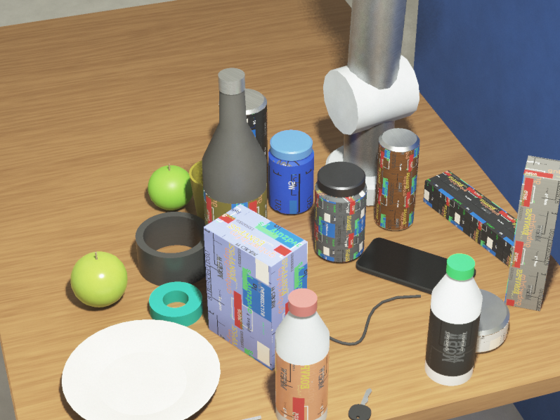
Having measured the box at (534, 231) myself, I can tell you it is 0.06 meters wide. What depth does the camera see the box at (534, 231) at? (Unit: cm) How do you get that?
Actual size ~ 6.0 cm (your figure)
Edge pixels: (515, 229), (553, 236)
Size in pixels = sqrt((553 - 515)**2 + (236 - 229)**2) = 39 px
Focal length ~ 1180 px
Depth = focal length * actual size / size in pixels = 1180 * 6.0 / 39 = 181.5 cm
